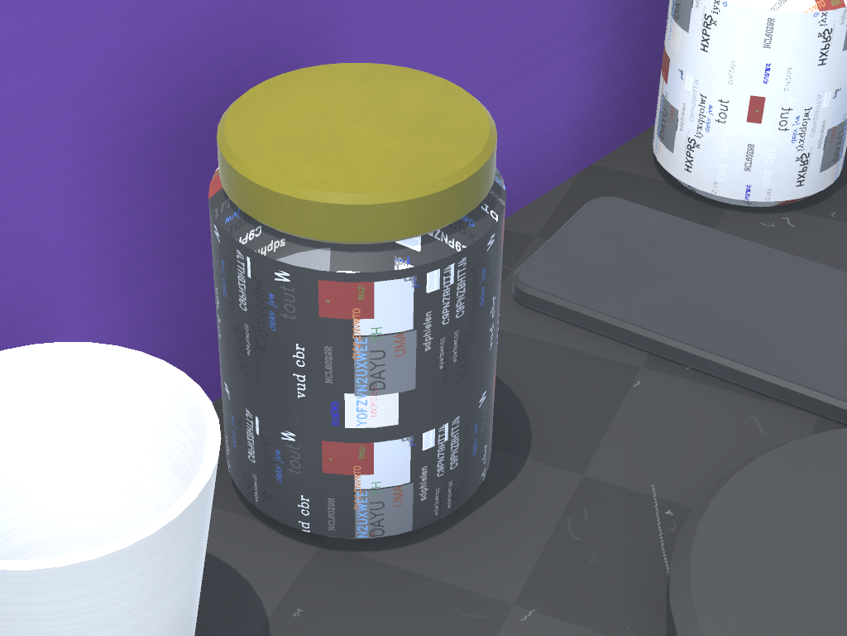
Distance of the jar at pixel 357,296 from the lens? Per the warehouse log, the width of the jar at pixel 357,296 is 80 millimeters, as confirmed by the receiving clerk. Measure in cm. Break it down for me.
Real size ≈ 8.0 cm (given)
Endpoints: (216, 301), (499, 301)
Apparent size = 499 − 216 = 283 px
Focal length ≈ 1620 px
Distance = focal length × real size / apparent size = 1620 × 8.0 / 283 = 45.8 cm
